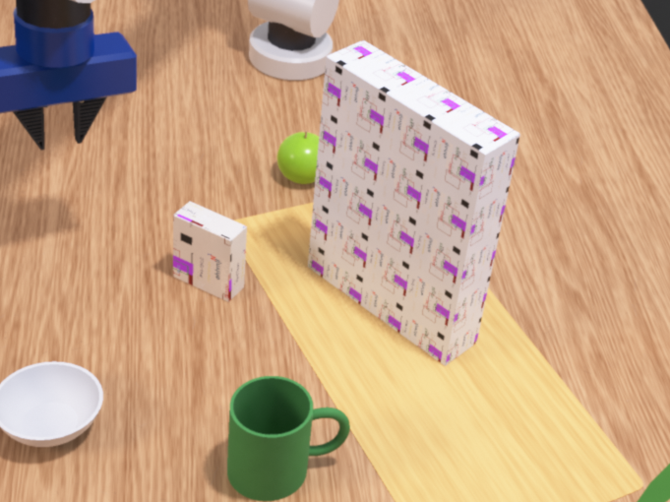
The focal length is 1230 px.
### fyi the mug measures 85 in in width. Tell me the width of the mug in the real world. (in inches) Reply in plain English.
Roughly 4.1 in. The 85 in figure must have the wrong number or unit.

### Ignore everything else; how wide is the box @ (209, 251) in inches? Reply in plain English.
I'd say 3.1 in.

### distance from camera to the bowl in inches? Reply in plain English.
Depth: 45.5 in.

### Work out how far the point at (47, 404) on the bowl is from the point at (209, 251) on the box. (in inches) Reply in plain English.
I'd say 8.7 in.

